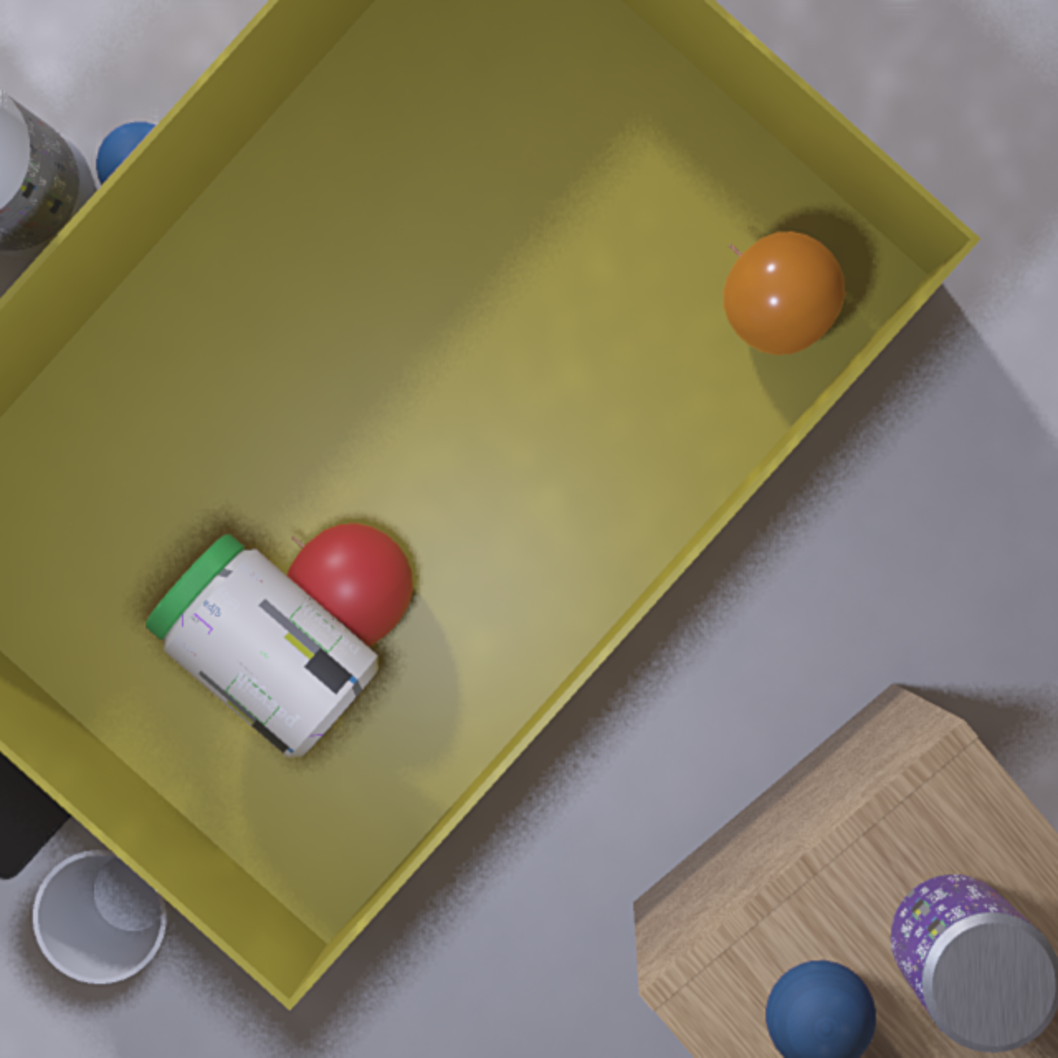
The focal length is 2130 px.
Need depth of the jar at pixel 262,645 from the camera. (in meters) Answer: Approximately 1.254 metres.
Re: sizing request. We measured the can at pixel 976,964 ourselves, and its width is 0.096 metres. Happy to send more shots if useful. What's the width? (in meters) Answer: 0.096 metres.
